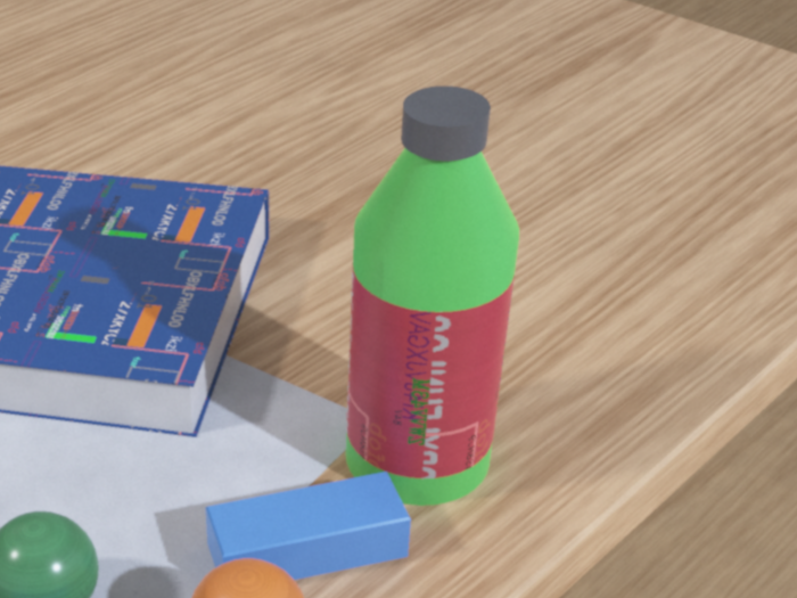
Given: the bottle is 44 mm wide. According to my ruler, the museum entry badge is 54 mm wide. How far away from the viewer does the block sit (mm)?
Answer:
~389 mm
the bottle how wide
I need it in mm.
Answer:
44 mm
